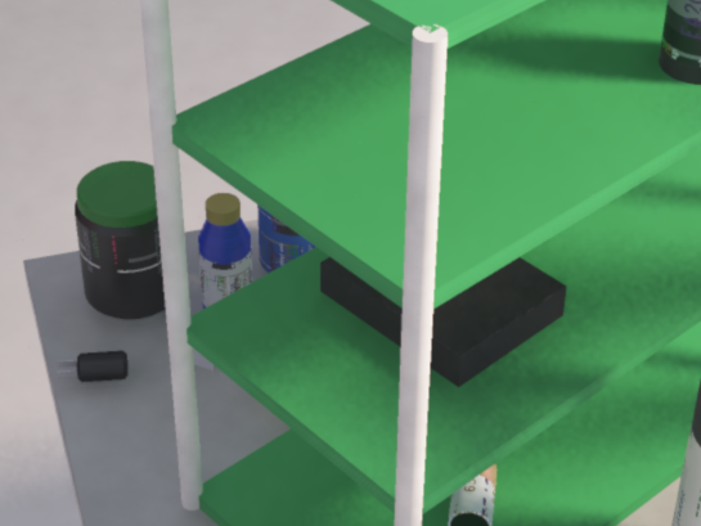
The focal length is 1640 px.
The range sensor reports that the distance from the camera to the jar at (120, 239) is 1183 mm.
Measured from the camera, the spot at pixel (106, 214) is 1175 mm away.
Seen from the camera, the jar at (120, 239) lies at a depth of 1183 mm.
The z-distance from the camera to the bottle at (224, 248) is 1188 mm.
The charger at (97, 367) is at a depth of 1174 mm.
